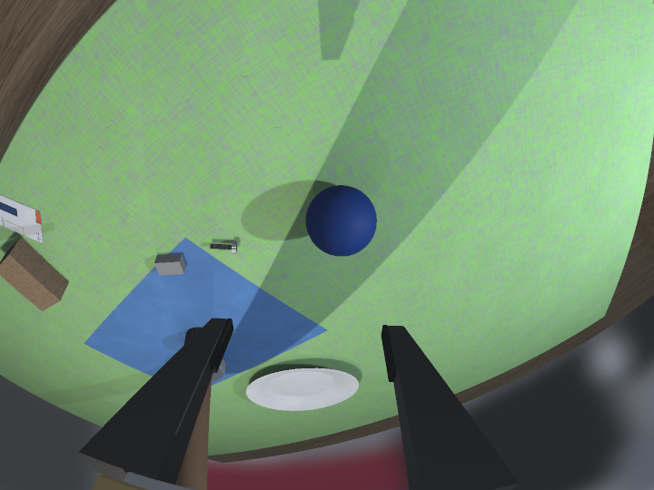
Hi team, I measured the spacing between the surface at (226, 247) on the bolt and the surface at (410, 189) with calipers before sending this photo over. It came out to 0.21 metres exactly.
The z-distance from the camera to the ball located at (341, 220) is 0.28 metres.
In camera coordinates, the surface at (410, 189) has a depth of 0.34 metres.
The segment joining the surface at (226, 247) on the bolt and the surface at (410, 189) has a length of 0.21 metres.
